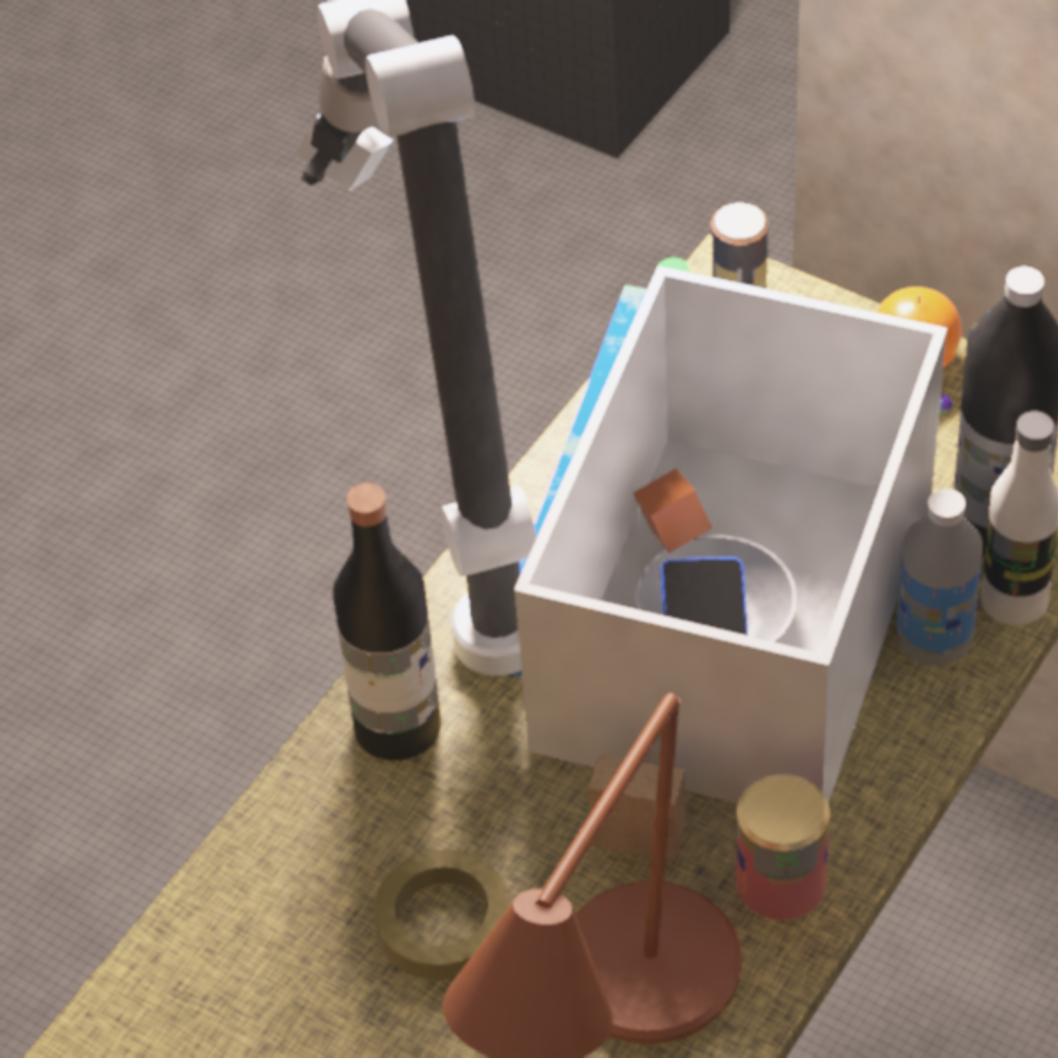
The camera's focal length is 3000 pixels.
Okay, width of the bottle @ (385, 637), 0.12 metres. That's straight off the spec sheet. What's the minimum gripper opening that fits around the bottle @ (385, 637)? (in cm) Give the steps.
Actual size = 12.0 cm (given)
Answer: 12.0 cm
